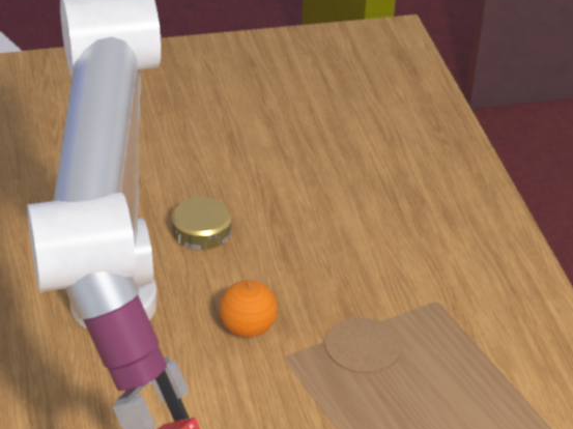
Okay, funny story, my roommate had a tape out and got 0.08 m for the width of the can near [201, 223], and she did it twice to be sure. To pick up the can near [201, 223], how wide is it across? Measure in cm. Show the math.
Physical size ≈ 8.0 cm (from the question)
So the width is 8.0 cm.
